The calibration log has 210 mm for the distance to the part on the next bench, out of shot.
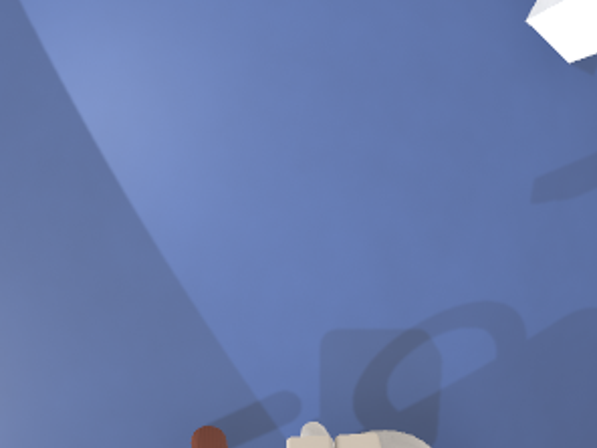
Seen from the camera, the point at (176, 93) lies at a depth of 210 mm.
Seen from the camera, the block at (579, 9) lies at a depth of 216 mm.
